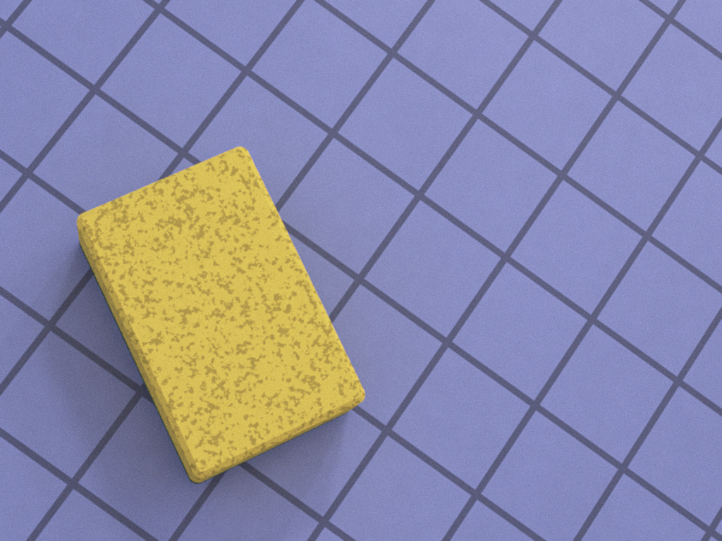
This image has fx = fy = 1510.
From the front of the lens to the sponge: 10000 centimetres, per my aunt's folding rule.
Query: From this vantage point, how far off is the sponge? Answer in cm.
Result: Roughly 52.6 centimetres. The 10000 centimetres figure must have the wrong number or unit.
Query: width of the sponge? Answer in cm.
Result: roughly 6.8 centimetres
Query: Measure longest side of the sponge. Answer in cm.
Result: It comes to about 10.2 centimetres.
